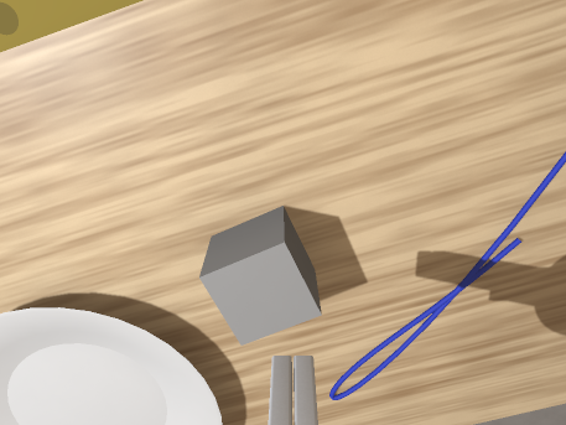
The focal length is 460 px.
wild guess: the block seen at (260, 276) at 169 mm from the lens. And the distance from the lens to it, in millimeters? 247 mm.
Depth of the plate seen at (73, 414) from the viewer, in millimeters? 346 mm.
